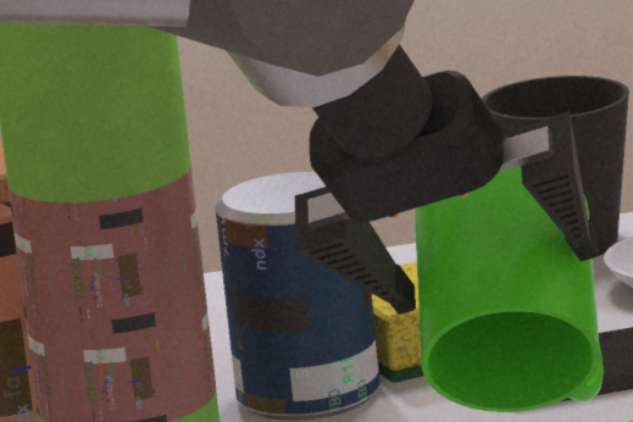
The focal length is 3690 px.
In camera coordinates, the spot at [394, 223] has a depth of 7.9 feet.
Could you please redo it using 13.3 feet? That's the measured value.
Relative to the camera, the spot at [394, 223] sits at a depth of 13.3 feet.
